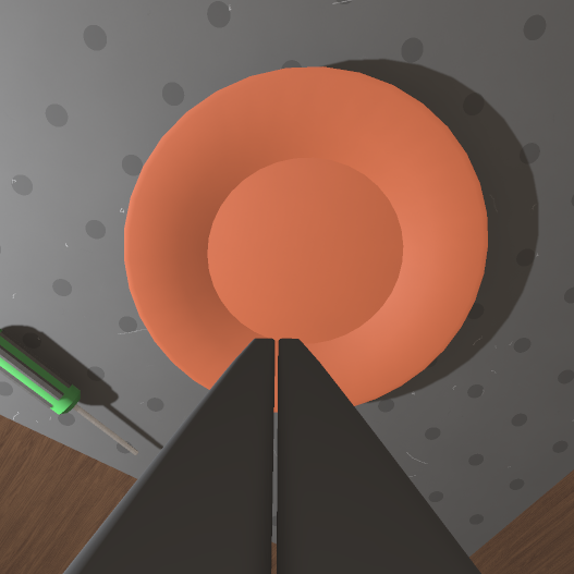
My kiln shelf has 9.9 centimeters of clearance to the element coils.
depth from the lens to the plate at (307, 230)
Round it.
About 25 centimeters.
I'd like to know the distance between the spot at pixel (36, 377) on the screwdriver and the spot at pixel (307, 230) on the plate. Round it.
roughly 18 centimeters
